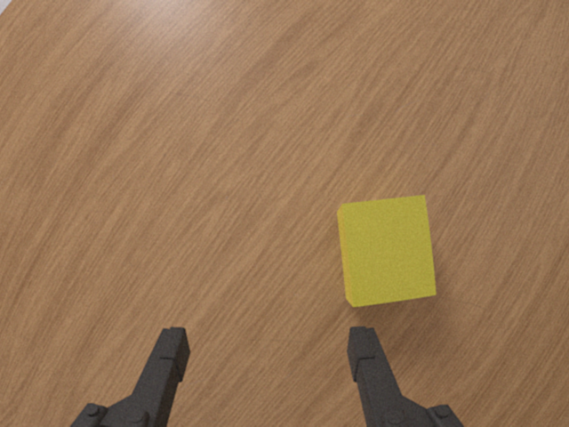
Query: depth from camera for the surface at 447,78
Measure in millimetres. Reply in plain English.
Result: Measured from the camera, the surface at 447,78 is 211mm away.
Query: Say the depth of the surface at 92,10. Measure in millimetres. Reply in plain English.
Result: Relative to the camera, the surface at 92,10 sits at a depth of 241mm.
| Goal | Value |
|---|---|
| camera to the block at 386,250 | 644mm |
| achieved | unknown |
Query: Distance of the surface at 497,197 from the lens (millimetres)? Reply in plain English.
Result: Seen from the camera, the surface at 497,197 lies at a depth of 199mm.
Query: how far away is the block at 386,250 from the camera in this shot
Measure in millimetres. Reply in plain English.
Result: The z-distance from the camera to the block at 386,250 is 168mm.
